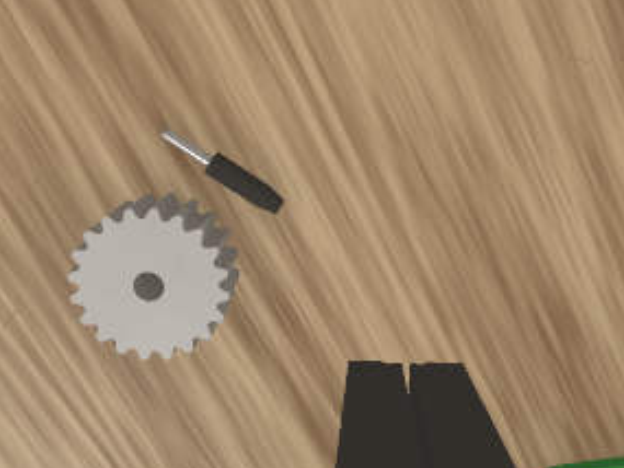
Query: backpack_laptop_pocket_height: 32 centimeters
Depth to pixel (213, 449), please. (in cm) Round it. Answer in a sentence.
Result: I'd estimate 25 centimeters.
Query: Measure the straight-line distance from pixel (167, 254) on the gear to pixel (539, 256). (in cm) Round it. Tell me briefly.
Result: Around 13 centimeters, point to point.
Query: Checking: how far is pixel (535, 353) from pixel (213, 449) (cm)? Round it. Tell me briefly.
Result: approx 13 centimeters
